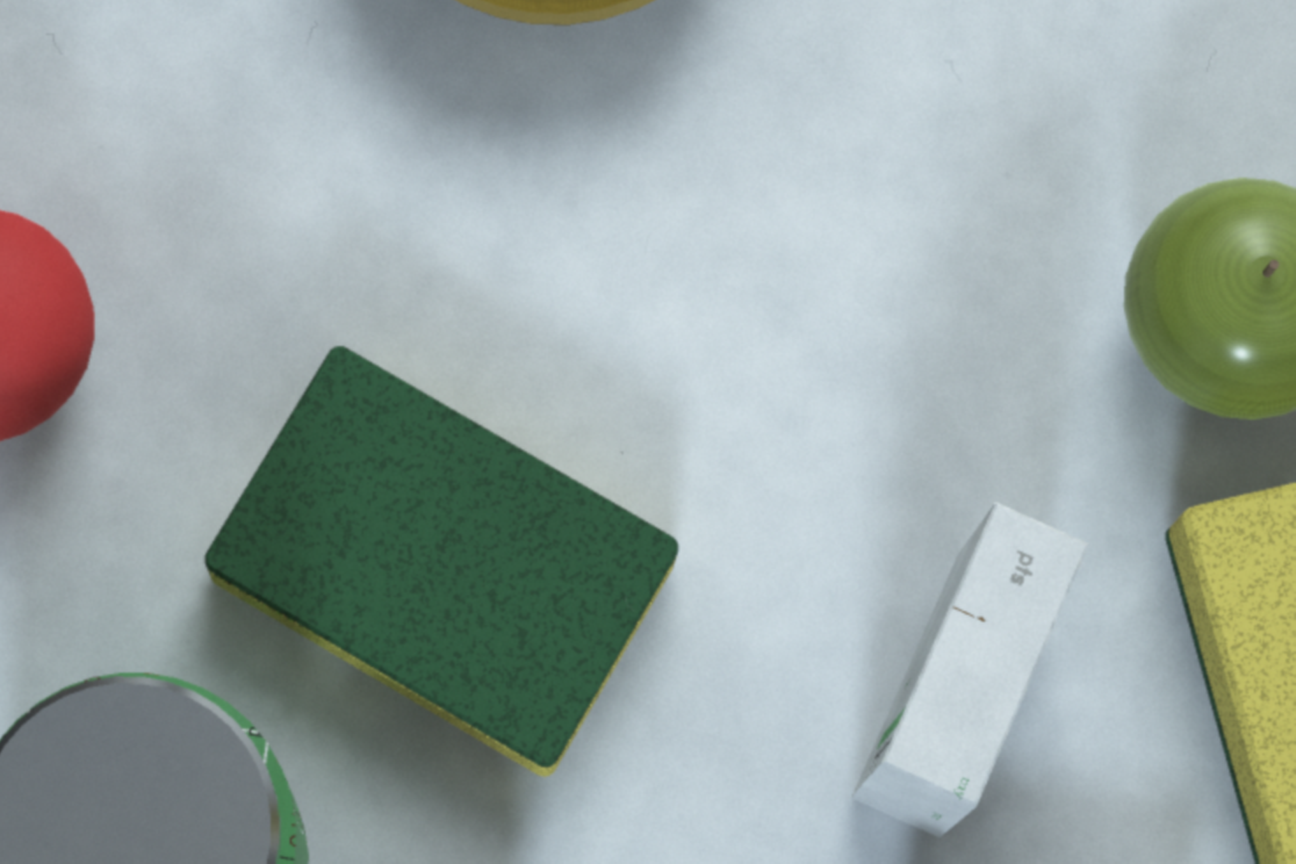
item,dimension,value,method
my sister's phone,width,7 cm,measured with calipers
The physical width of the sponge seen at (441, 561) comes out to 7.3 cm.
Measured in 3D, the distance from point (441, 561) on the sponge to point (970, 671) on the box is 15.1 cm.
